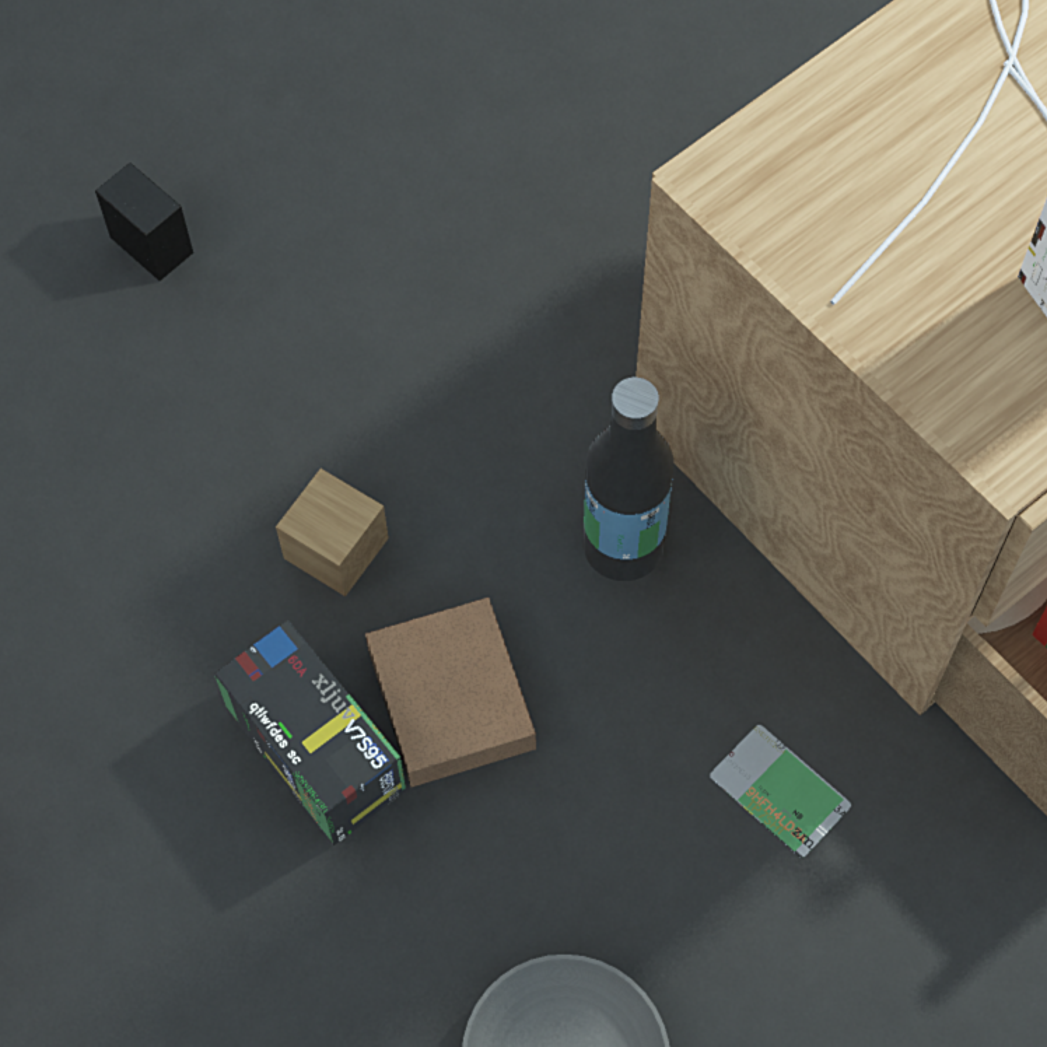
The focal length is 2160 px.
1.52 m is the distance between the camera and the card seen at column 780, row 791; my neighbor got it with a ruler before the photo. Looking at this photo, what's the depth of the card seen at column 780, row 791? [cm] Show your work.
Depth = 152.0 cm (from the question)
There's nothing to calculate: the depth is 152.0 cm.
